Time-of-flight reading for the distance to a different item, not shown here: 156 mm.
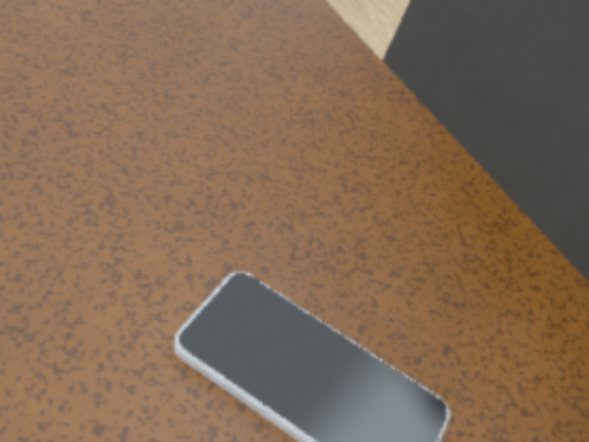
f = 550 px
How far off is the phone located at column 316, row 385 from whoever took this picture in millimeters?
276 mm from the camera.
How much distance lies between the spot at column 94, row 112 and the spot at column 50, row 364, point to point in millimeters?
~198 mm
